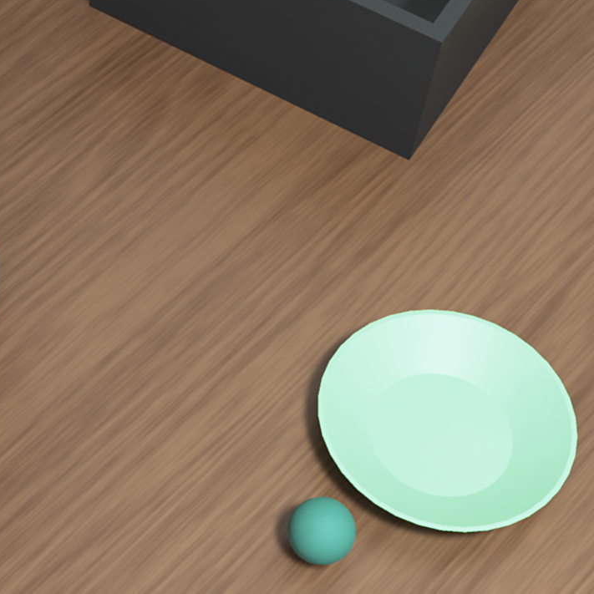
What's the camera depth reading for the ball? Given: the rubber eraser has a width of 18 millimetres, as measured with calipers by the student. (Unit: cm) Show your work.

Real span ≈ 3.9 cm
Edges: (287, 530), (355, 530)
Span in the image = 355 - 287 = 68 px
Focal length ≈ 1940 px
Depth = focal length * real span / span in the image = 1940 * 3.9 / 68 = 111.3 cm
